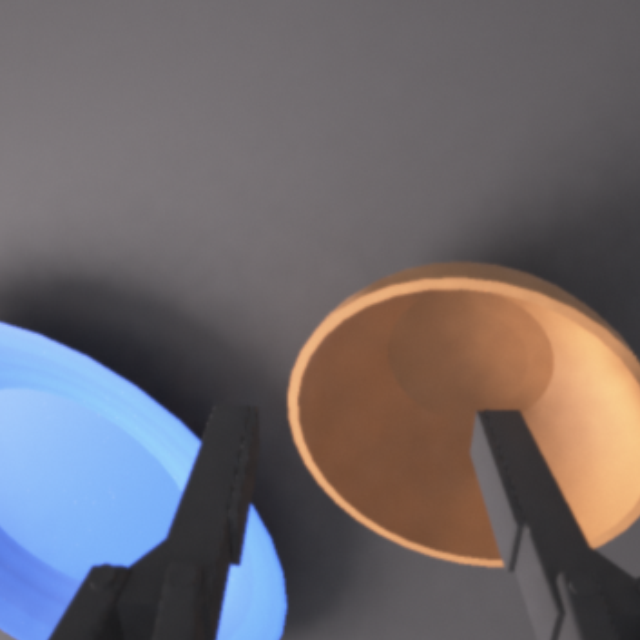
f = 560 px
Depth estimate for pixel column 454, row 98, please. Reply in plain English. The range from the camera to pixel column 454, row 98 is 15.7 centimetres.
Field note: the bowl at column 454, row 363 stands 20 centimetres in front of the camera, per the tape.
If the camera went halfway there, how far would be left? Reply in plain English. It works out to 10 centimetres.
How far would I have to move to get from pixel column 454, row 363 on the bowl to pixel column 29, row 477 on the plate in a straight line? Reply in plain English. Measured point to point, pixel column 454, row 363 on the bowl and pixel column 29, row 477 on the plate are 24.1 centimetres apart.
